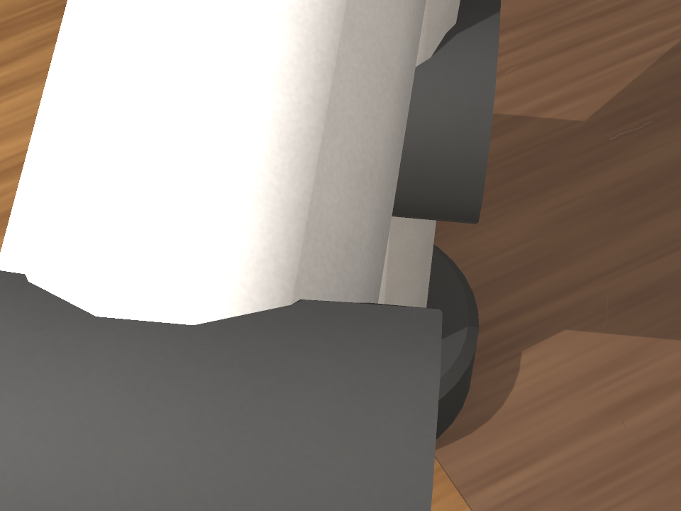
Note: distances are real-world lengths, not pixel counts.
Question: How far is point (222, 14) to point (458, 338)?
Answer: About 31.9 centimeters.

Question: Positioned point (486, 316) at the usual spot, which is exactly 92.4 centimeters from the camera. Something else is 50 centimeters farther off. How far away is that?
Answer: That comes to 142.4 centimeters.

